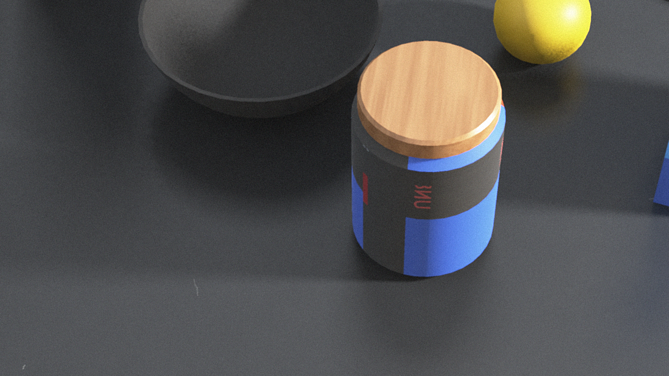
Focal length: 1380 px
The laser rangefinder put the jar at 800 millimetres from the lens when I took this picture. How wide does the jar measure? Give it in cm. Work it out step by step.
Depth = 80.0 cm, as given
Edges: (352, 159), (500, 159)
Apparent size = 500 − 352 = 148 px
Physical size = depth × apparent size / focal length = 80.0 × 148 / 1380 = 8.6 cm
